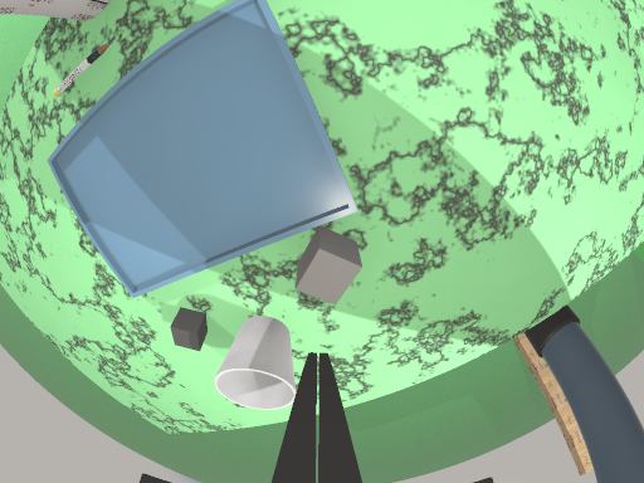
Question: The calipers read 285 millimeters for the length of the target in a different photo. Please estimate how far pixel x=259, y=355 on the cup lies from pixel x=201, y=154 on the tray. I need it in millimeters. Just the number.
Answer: 175

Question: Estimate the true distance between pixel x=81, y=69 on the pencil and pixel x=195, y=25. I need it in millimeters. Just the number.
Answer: 122

